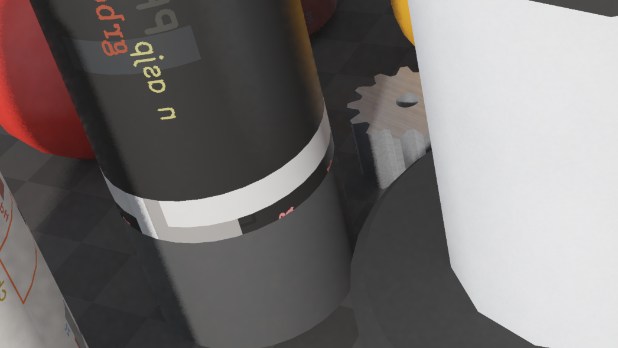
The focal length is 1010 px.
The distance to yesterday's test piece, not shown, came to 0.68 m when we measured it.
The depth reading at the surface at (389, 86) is 0.316 m.
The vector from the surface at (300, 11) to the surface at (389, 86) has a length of 0.083 m.
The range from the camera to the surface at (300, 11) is 0.238 m.
